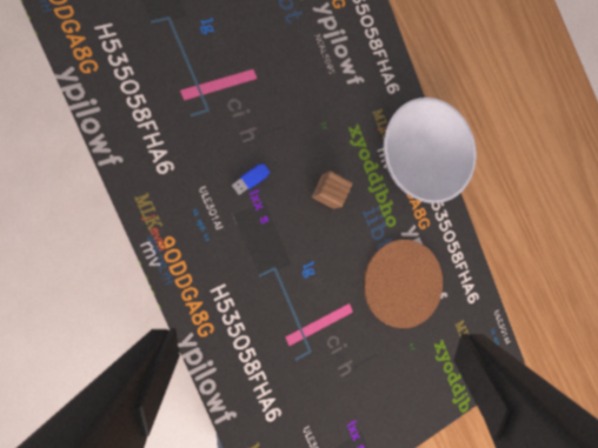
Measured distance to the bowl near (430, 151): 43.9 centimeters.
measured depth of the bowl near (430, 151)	43.9 centimeters
